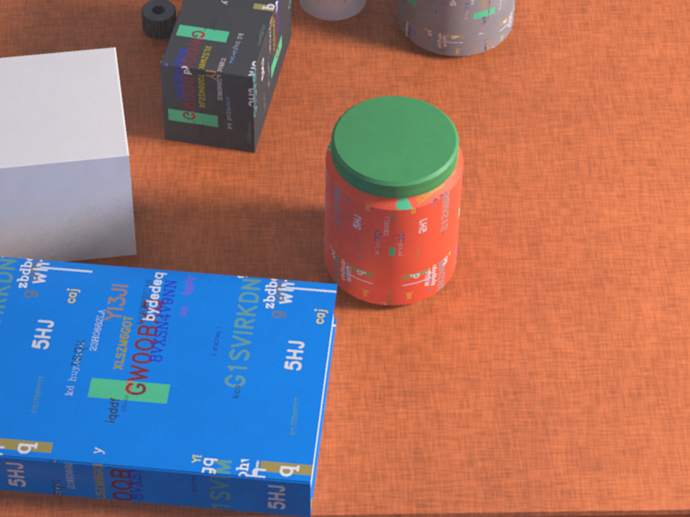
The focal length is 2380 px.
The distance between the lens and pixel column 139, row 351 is 1.5 metres.
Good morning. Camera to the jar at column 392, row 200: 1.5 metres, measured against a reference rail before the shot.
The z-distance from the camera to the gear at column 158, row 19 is 1.73 metres.
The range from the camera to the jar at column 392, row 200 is 1.5 metres.
